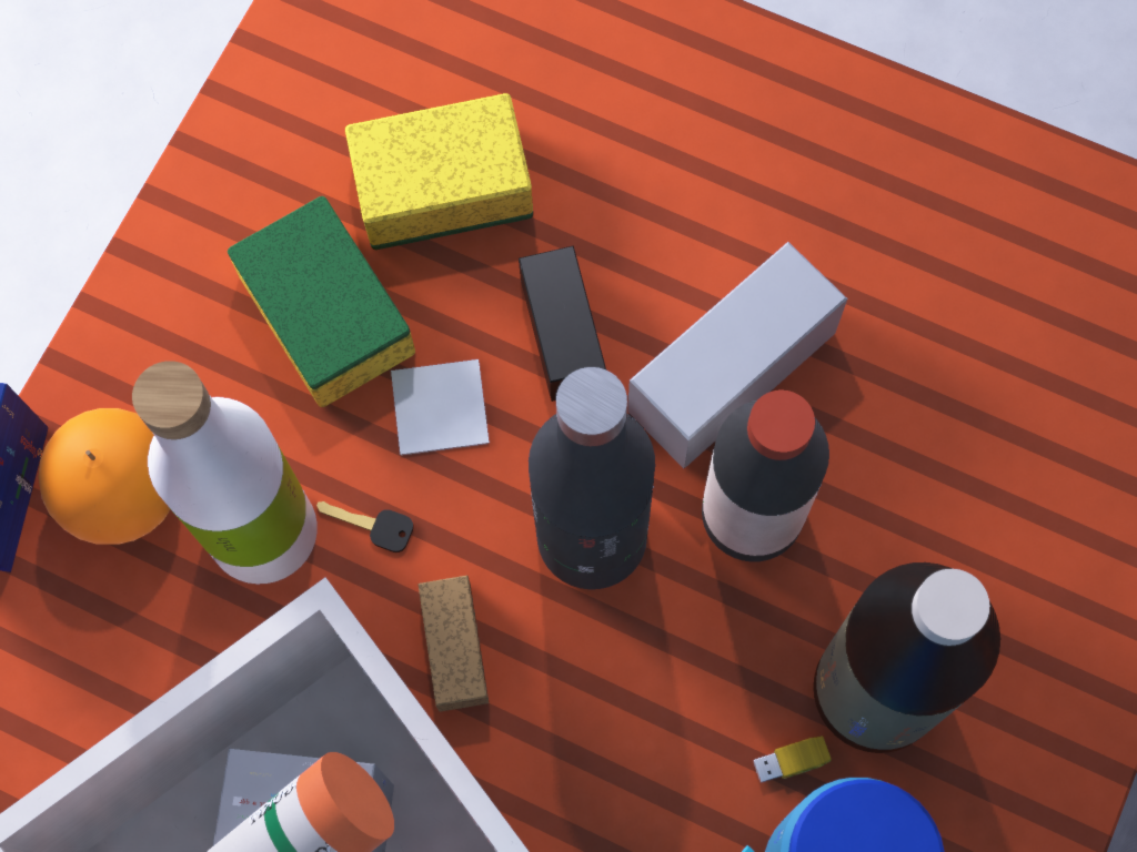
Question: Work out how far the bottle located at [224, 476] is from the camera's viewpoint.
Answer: 82.8 cm

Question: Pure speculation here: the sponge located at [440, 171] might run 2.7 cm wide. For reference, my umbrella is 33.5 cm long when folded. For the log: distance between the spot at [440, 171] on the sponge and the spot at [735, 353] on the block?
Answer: 19.7 cm

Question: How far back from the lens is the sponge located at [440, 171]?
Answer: 100.8 cm

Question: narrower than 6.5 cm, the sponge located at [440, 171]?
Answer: no

